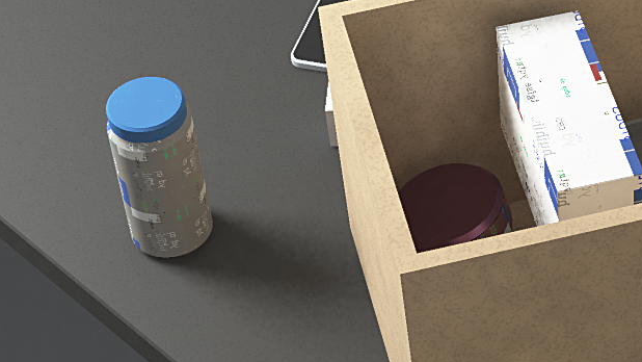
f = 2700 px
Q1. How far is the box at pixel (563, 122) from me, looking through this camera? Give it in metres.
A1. 1.79 m

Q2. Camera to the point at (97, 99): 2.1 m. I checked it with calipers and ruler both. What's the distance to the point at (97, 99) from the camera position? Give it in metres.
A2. 2.1 m

